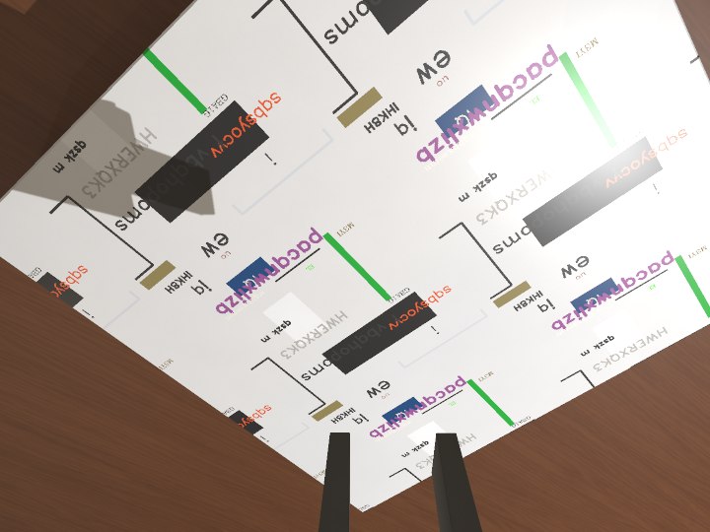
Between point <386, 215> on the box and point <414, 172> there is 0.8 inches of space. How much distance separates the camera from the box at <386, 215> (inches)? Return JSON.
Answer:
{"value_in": 8.4}
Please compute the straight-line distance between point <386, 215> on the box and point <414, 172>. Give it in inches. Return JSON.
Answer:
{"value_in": 0.8}
